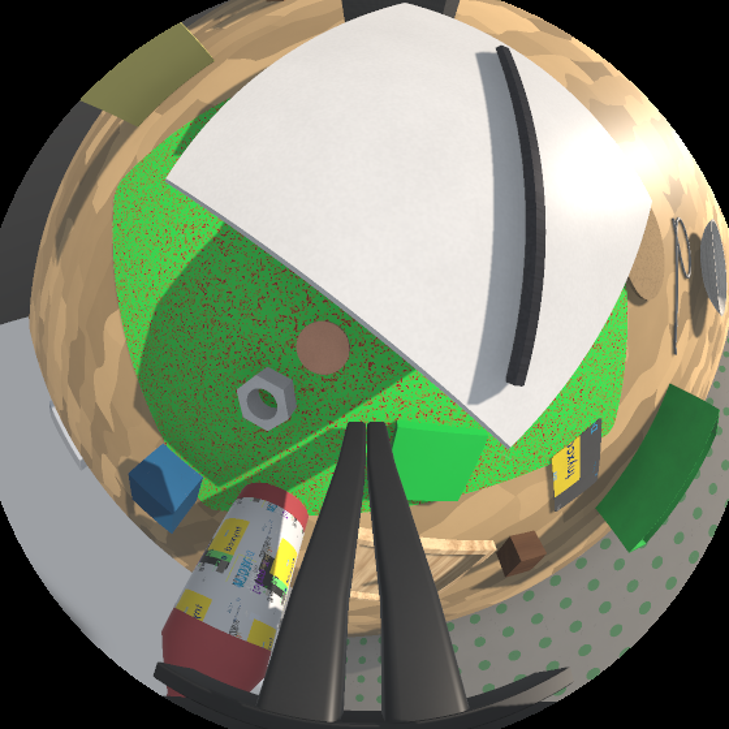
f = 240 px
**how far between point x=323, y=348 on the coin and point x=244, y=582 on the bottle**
around 12.3 cm

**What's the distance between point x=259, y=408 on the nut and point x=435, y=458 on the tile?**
around 9.6 cm

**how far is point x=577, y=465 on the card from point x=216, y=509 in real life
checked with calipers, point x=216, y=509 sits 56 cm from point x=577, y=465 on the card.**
56 cm

